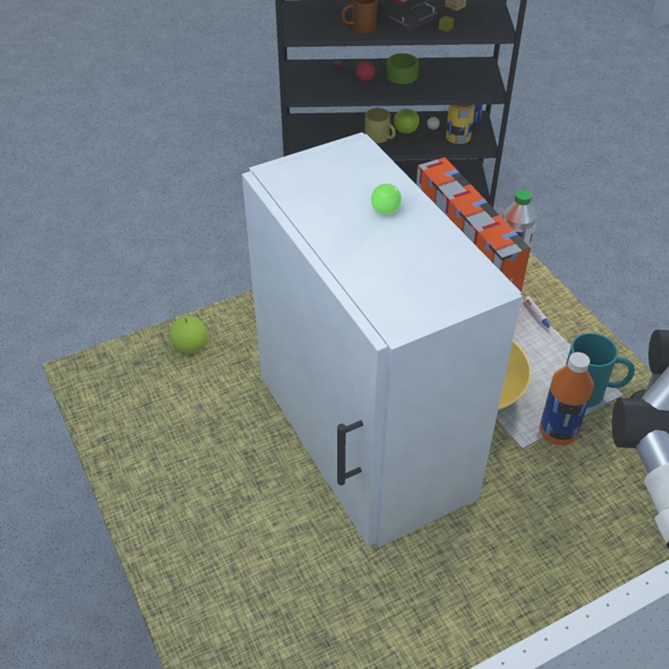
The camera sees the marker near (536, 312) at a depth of 164 cm.
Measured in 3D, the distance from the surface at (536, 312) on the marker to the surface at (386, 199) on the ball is 60 cm.
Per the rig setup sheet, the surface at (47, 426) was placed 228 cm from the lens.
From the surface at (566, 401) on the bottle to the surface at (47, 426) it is 145 cm.
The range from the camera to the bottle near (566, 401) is 134 cm.
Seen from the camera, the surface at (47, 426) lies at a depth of 228 cm.
